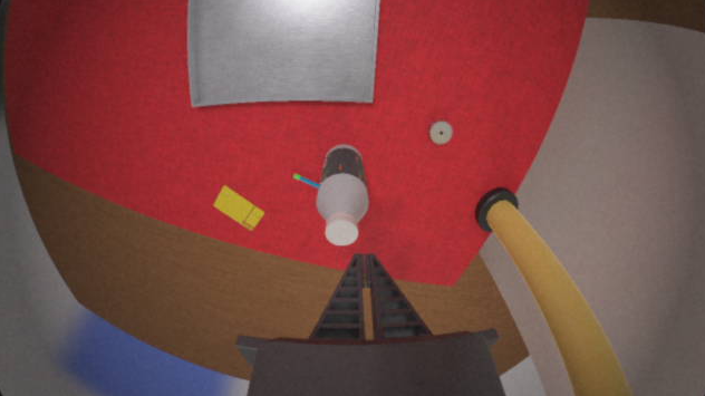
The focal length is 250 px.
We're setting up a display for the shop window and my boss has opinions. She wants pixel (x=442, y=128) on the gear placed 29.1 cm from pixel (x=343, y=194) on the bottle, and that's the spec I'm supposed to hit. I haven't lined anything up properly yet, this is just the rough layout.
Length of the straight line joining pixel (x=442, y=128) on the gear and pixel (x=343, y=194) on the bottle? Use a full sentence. The 3D distance between pixel (x=442, y=128) on the gear and pixel (x=343, y=194) on the bottle comes to 19.1 cm.
